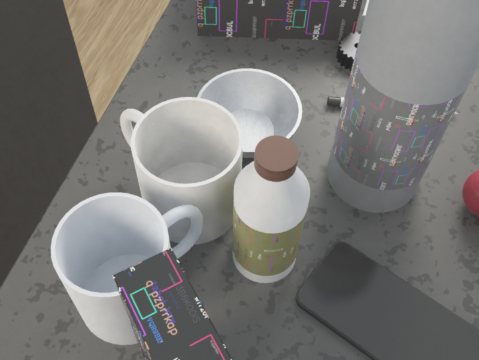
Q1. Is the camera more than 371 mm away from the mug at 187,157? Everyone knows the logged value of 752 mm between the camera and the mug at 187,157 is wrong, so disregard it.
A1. yes

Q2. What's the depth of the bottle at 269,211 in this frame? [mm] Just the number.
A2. 427

